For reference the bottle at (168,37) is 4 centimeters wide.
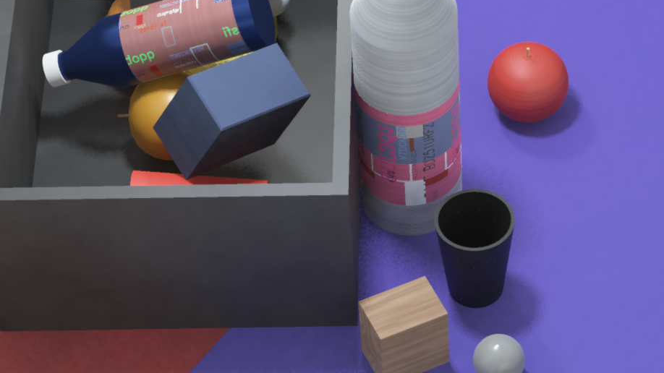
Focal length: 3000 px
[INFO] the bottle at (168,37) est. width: 4 centimeters
